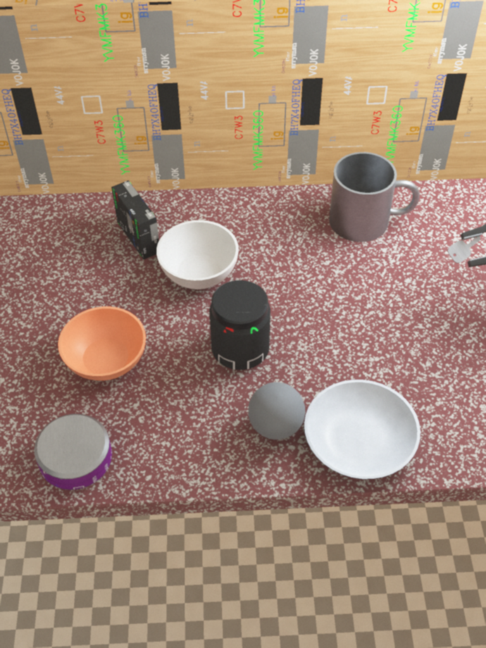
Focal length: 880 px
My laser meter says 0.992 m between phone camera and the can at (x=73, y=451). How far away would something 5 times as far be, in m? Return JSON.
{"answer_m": 4.96}
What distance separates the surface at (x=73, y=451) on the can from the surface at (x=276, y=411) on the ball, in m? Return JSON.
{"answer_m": 0.234}
